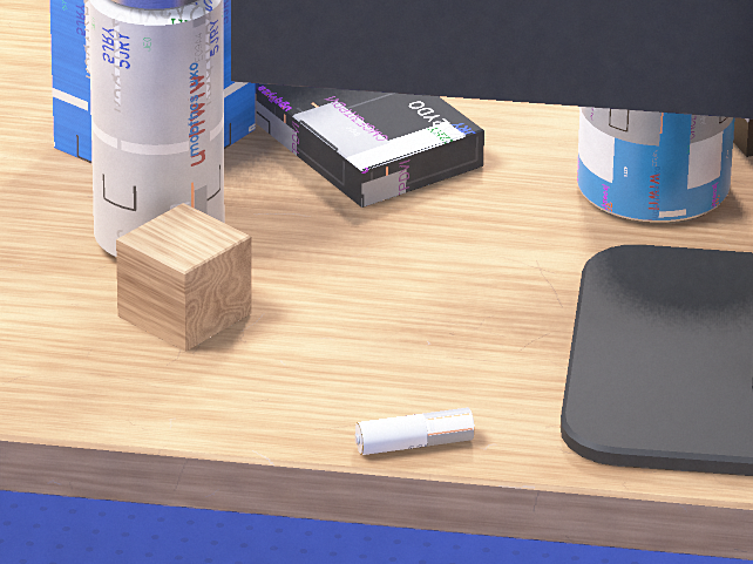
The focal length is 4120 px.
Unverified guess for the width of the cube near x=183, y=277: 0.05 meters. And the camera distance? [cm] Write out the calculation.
True size ~ 5.9 cm
Endpoints: (118, 278), (250, 276)
Apparent size = sqrt((250 - 118)**2 + (278 - 276)**2) = 132 px
Depth = focal length * true size / apparent size = 4120 * 5.9 / 132 = 184.2 cm
